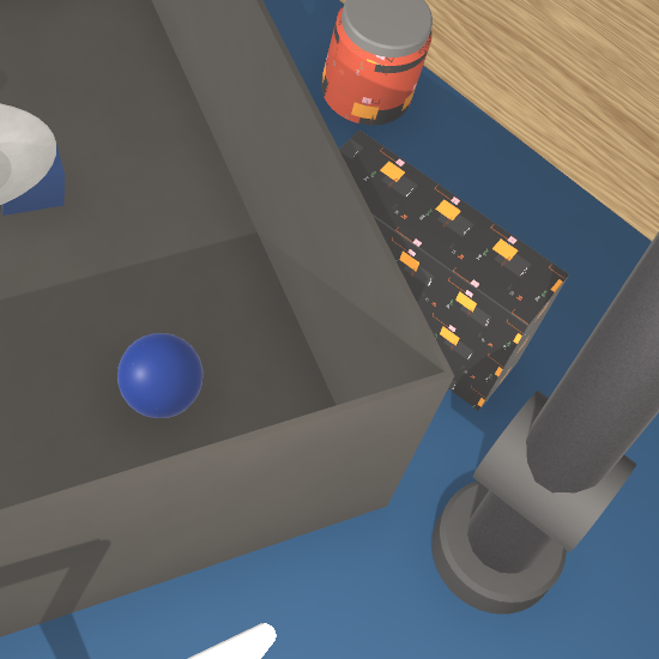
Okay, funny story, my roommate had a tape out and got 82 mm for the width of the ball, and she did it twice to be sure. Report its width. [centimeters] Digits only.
8.2
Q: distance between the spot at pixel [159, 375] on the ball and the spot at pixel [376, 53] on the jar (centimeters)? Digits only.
45.7
